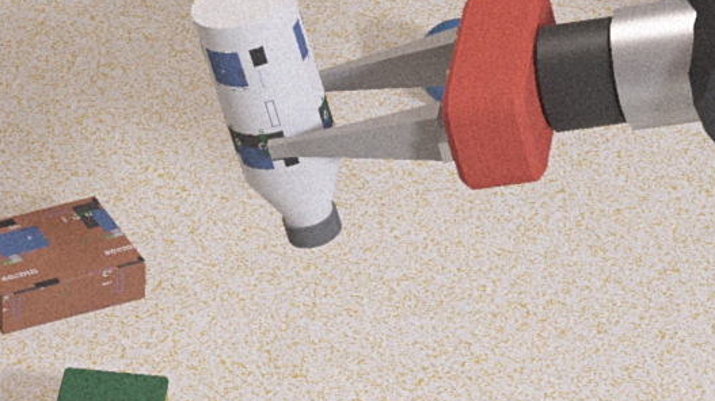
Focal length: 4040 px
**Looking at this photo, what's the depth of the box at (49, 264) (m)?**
2.36 meters

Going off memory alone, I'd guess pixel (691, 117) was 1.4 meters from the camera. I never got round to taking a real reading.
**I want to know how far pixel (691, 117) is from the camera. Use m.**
2.07 meters

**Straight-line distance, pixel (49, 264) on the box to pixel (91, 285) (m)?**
0.03 meters

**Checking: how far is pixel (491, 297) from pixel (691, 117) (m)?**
0.35 meters

